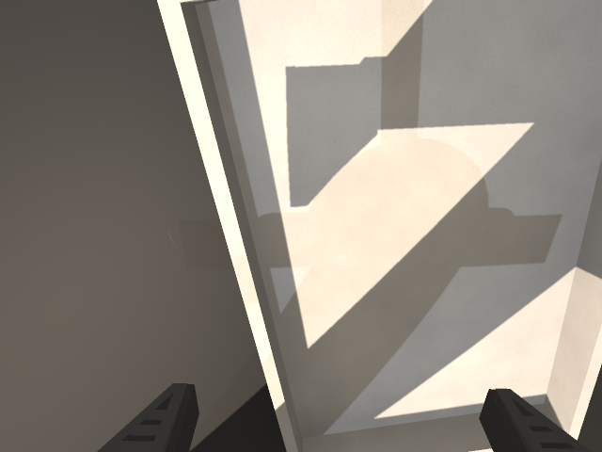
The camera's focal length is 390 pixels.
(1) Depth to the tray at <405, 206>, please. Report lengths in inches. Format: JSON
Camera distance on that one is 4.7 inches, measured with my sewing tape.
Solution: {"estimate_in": 4.7}
